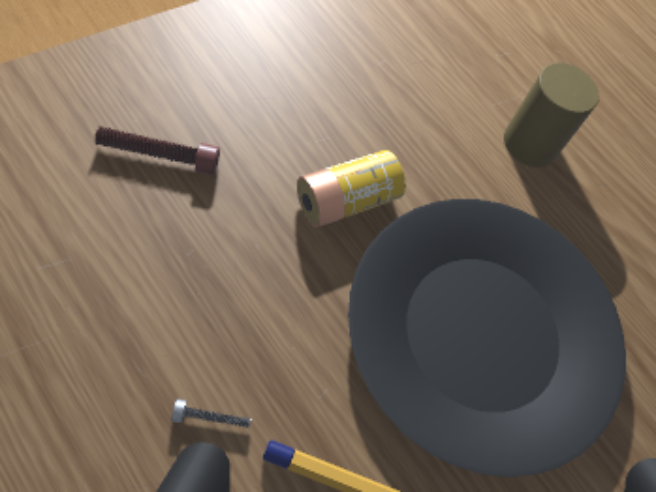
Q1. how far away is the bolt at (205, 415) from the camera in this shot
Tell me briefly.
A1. That's 0.379 meters.

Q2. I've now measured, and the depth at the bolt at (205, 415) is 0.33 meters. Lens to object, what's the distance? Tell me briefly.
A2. That's 0.33 meters.

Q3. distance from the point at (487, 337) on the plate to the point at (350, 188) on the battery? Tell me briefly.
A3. I get 0.108 meters.

